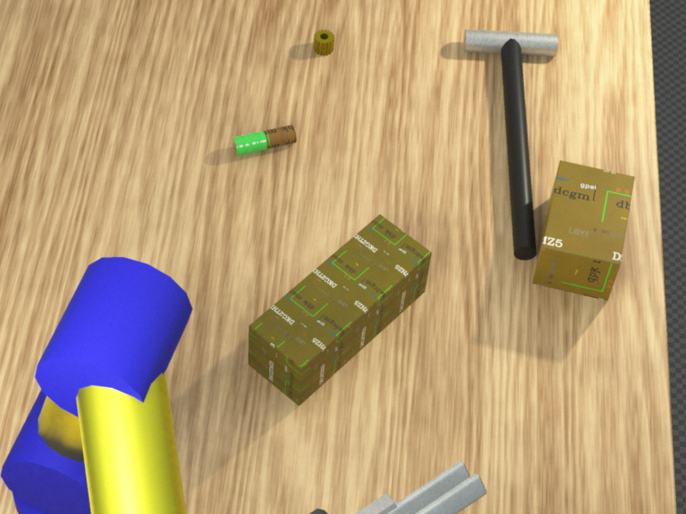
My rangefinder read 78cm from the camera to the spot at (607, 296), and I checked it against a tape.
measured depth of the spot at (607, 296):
78cm
